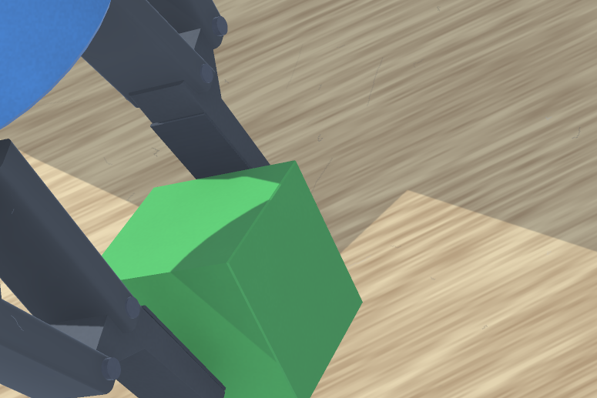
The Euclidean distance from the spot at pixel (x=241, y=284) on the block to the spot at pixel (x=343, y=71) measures 178 millimeters.
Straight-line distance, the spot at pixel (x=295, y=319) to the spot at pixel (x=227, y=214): 29 millimeters.
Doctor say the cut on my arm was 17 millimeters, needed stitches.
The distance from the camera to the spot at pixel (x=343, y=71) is 540 millimeters.
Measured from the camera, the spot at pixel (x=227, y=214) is 392 millimeters away.
